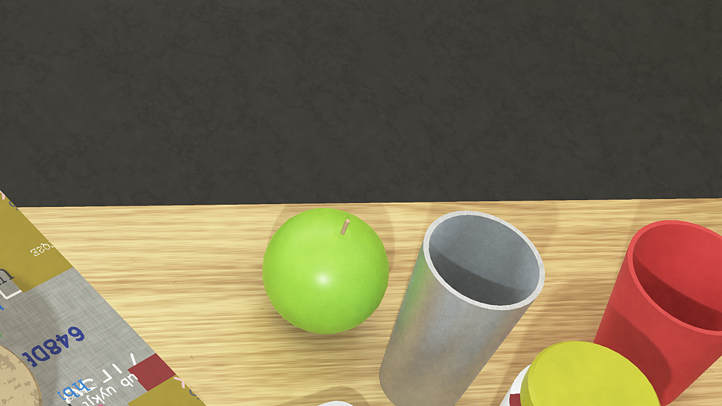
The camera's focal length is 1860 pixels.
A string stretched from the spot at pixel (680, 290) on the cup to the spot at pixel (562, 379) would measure 20 centimetres.
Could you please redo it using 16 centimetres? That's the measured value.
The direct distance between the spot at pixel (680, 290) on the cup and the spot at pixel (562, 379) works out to 16 centimetres.
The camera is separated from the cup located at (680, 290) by 88 centimetres.
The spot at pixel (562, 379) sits 74 centimetres from the camera.
